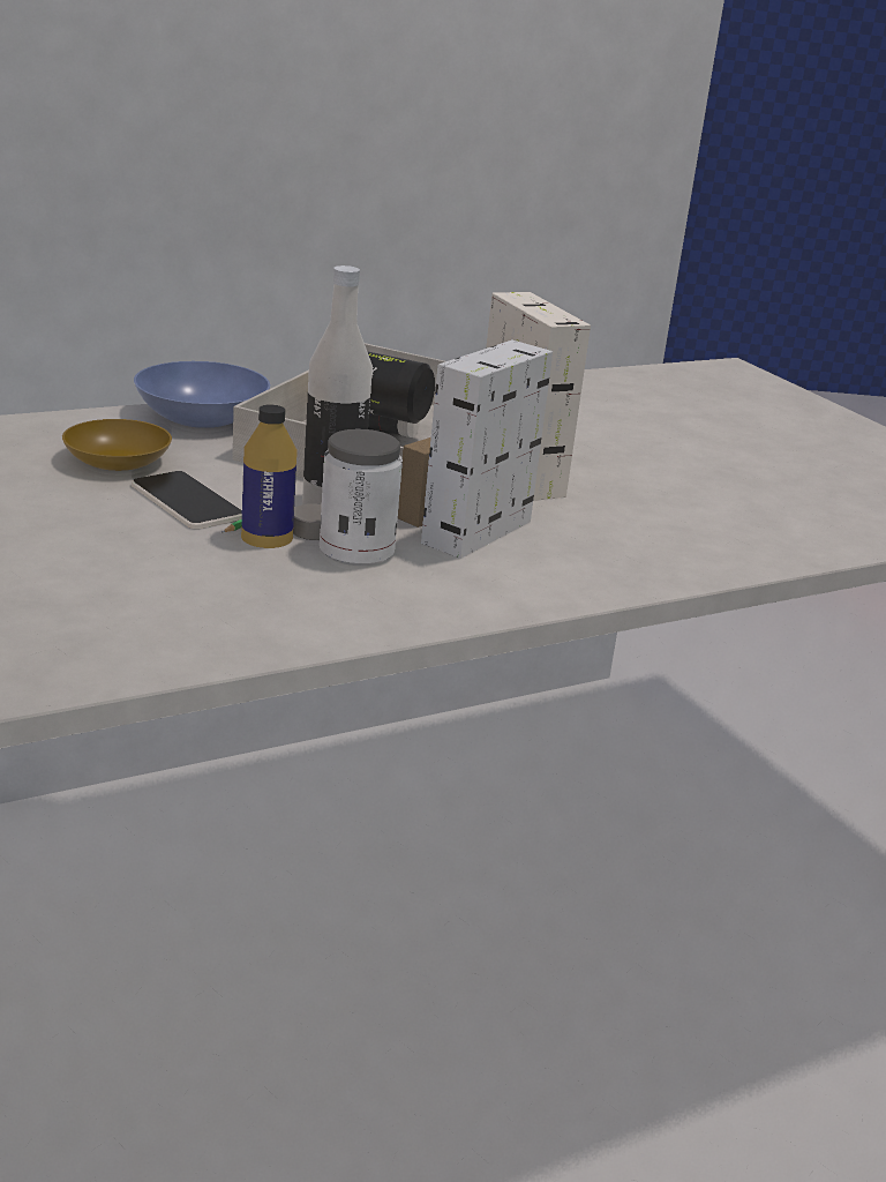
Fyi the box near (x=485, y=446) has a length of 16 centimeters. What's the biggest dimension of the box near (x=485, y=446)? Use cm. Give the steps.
True span ≈ 16.0 cm (given)
There's nothing to calculate: the length is 16.0 cm.
